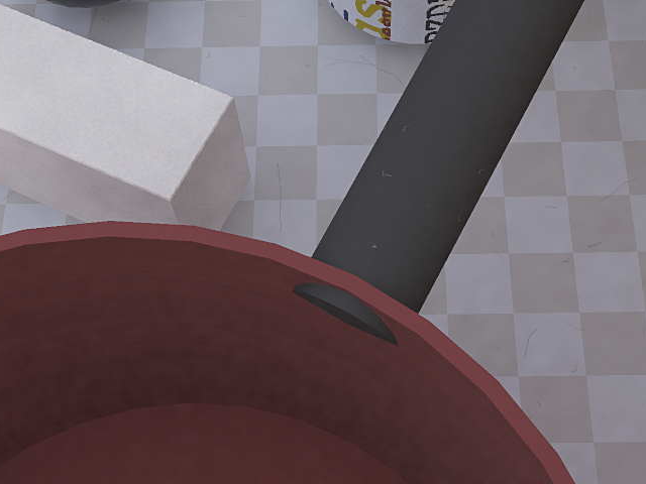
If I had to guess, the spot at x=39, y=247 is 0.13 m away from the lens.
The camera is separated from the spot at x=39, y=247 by 0.183 m.
